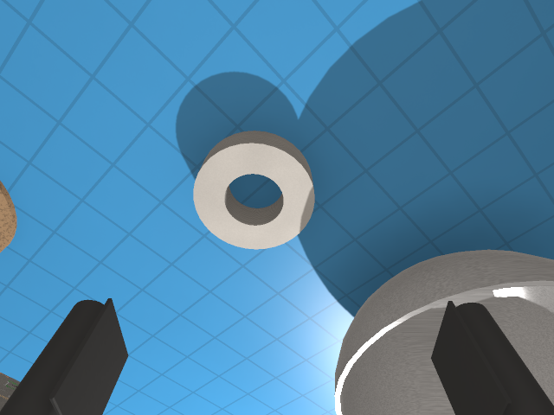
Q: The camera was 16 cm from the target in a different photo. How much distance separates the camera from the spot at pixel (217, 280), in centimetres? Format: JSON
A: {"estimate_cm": 24.8}
